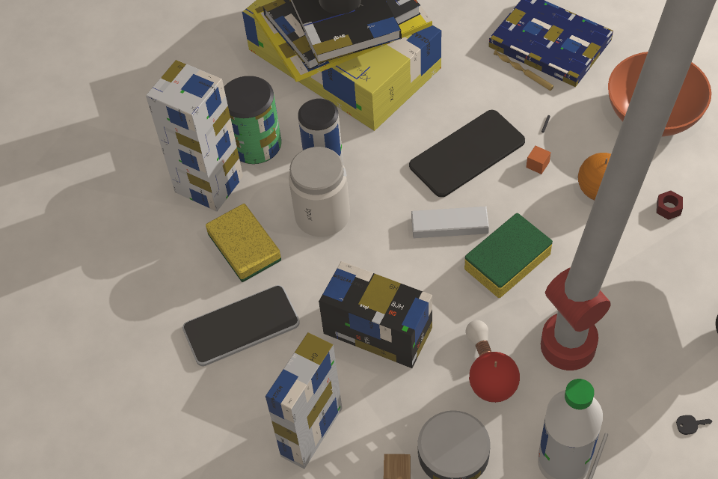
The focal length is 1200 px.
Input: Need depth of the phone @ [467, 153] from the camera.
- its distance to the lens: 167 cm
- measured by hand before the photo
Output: 167 cm
